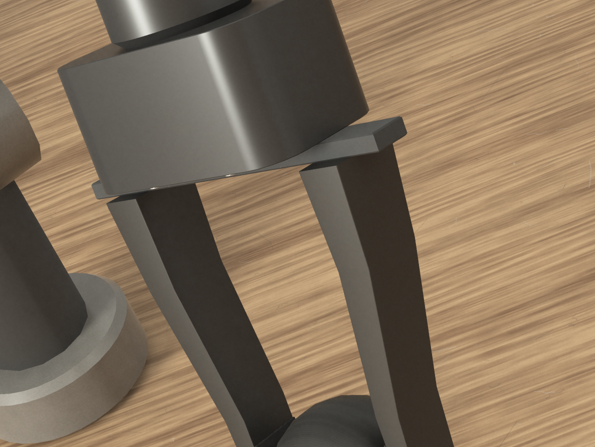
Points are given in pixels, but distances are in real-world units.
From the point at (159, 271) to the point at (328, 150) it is 9 cm.
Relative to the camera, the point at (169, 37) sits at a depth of 48 cm.
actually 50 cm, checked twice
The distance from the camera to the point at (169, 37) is 50 cm.
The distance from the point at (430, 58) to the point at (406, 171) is 11 cm.
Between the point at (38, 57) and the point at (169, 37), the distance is 69 cm.
